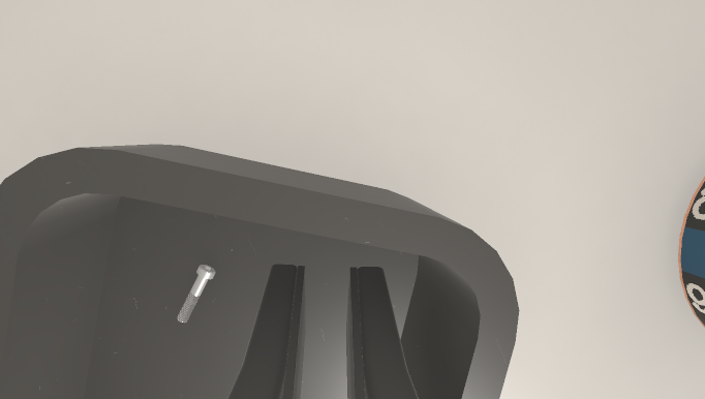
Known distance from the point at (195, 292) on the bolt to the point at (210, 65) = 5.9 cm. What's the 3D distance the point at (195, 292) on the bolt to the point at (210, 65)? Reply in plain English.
5.9 cm, going by the figure you gave.
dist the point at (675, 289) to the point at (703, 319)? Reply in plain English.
I get 1 cm.
